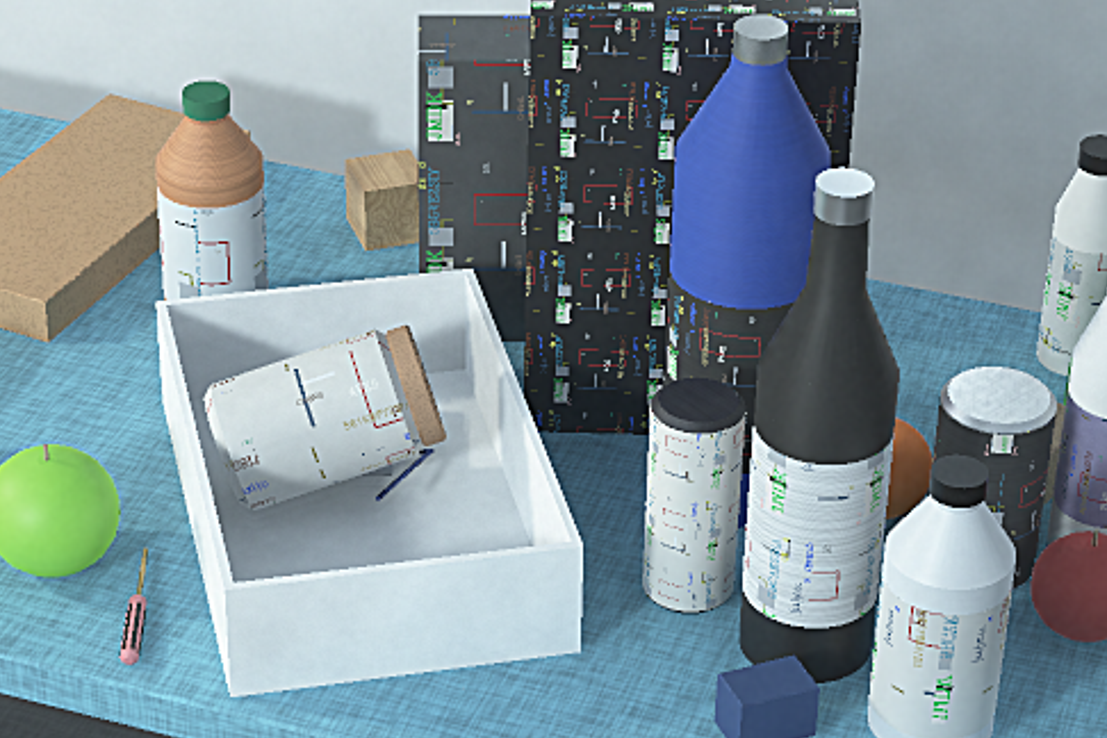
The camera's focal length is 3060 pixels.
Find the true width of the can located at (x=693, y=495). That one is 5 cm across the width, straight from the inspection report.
In reality, the can located at (x=693, y=495) is 5 cm wide.
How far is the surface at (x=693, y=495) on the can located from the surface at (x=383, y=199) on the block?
The distance from the surface at (x=693, y=495) on the can to the surface at (x=383, y=199) on the block is 44 cm.
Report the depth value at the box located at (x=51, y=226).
Measured from the camera, the box located at (x=51, y=226) is 200 cm away.
